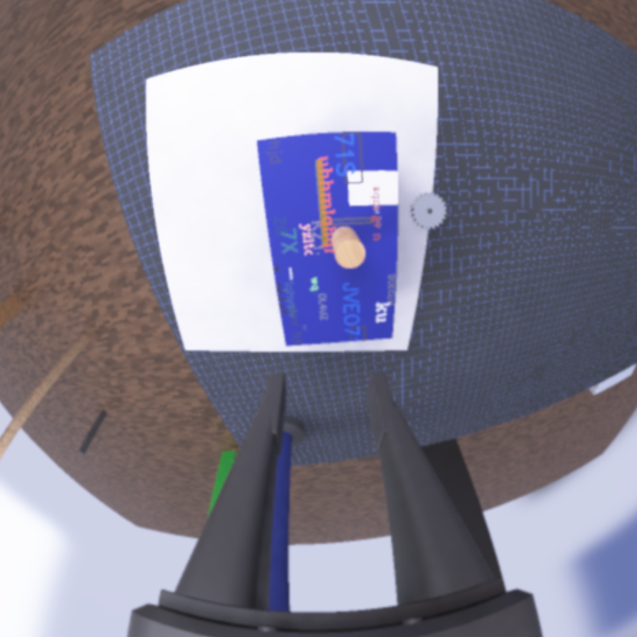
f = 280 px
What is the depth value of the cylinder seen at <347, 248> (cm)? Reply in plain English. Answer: The distance between the lens and the cylinder seen at <347, 248> is 21.4 centimeters.
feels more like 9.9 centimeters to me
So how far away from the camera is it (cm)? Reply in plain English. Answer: The cylinder seen at <347, 248> is at a depth of 21.4 centimeters.
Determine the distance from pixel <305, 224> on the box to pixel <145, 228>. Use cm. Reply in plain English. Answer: As the crow flies, pixel <305, 224> on the box to pixel <145, 228> is 25.3 centimeters.
